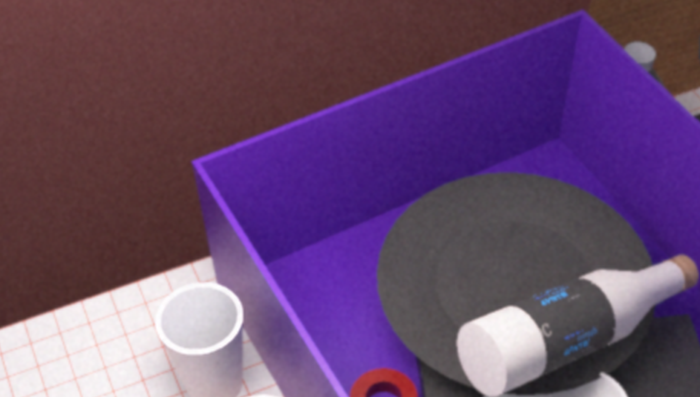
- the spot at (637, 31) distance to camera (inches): 89
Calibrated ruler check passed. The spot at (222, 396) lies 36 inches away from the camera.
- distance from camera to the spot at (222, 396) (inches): 36
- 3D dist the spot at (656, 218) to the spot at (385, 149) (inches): 11
